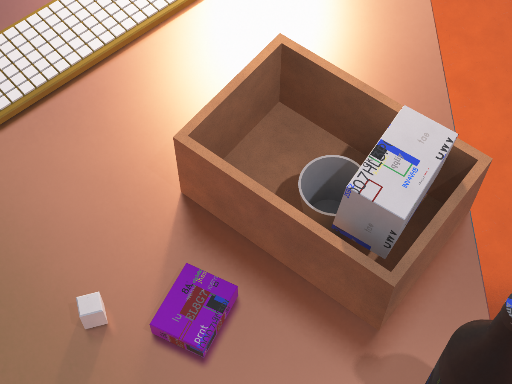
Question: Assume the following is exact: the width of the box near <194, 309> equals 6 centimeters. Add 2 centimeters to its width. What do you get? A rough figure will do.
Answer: 8 centimeters

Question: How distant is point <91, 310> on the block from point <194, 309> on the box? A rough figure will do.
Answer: 10 centimeters

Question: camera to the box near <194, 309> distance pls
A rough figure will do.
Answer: 79 centimeters

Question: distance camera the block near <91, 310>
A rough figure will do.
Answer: 78 centimeters

